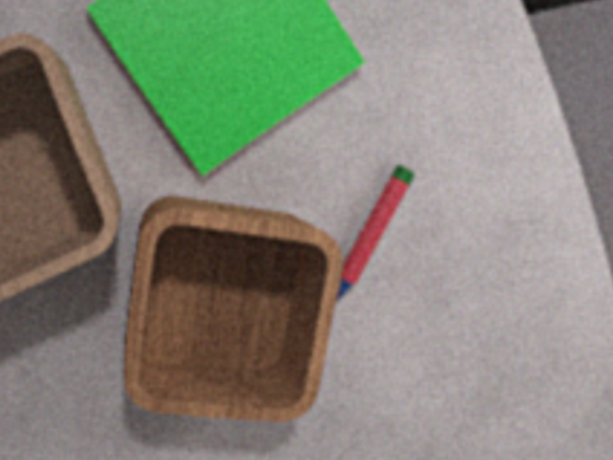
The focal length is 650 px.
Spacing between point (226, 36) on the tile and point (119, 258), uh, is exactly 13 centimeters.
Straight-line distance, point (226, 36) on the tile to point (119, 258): 13 centimeters.
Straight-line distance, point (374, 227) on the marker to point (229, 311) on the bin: 9 centimeters.
